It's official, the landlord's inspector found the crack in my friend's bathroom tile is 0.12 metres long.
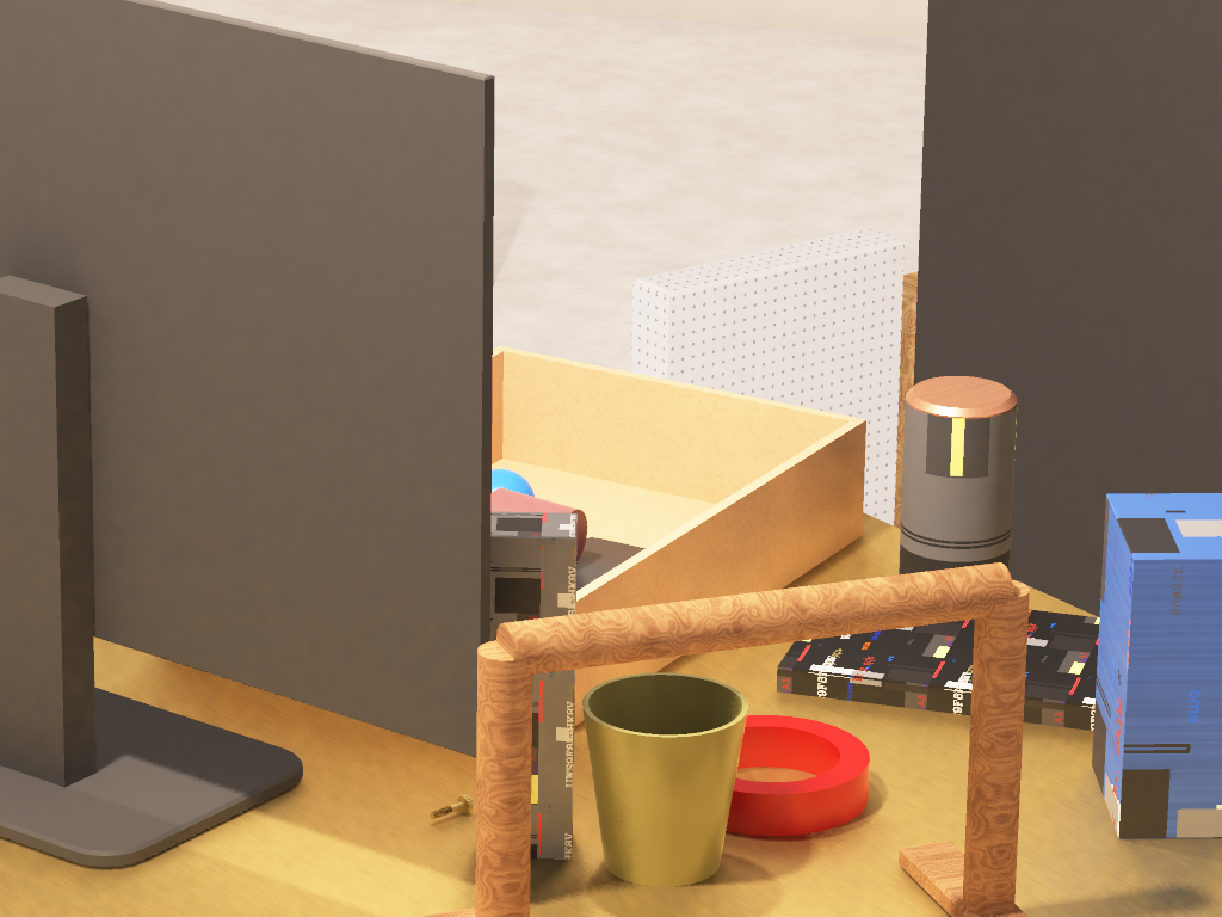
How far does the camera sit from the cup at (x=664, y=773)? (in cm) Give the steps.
Real span ≈ 7.3 cm
Edge pixels: (593, 779), (734, 779)
Apparent span = 734 - 593 = 141 px
Focal length ≈ 5110 px
Distance from the camera = focal length · real span / apparent span = 5110 · 7.3 / 141 = 264.6 cm
